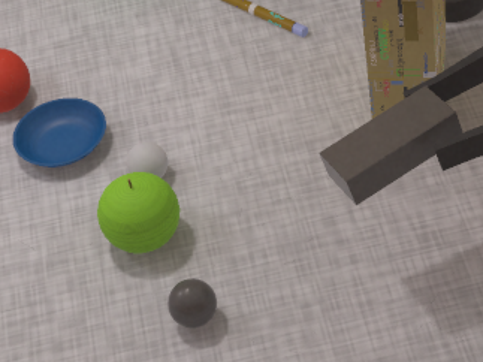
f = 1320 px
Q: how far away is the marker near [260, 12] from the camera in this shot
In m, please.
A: 1.41 m
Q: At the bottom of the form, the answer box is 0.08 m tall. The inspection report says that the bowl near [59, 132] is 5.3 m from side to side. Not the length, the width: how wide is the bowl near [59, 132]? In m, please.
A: I think there's been a mix-up: it looks like 0.09 m, not 5.3 m.
